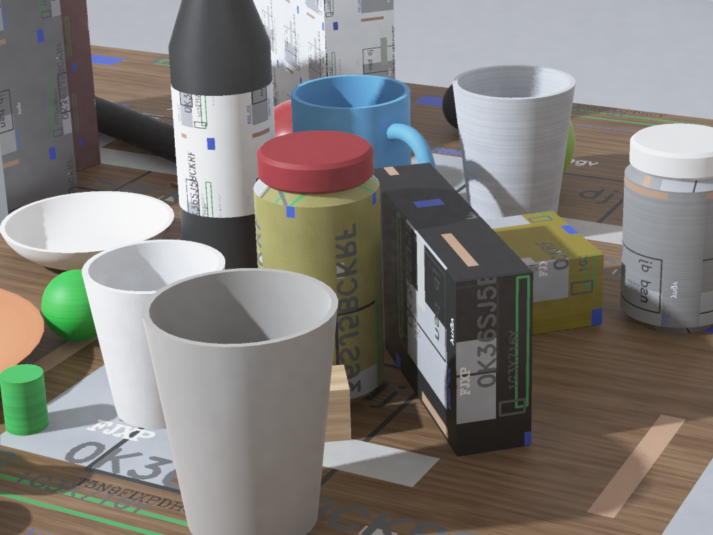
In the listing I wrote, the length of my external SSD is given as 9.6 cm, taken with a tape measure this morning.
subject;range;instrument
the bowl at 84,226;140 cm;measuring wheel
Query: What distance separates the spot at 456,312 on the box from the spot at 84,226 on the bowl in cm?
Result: It comes to 49.2 cm.
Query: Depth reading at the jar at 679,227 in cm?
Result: It's 115.7 cm away.
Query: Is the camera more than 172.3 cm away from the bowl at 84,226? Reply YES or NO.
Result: NO.
